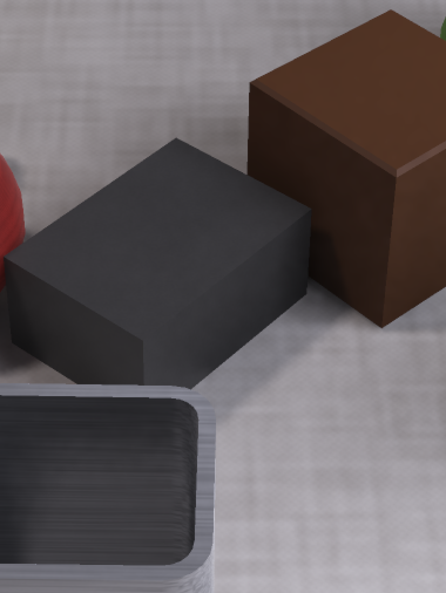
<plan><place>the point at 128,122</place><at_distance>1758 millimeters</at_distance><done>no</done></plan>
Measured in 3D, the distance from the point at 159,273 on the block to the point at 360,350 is 67 millimeters.
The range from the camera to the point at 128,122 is 593 millimeters.
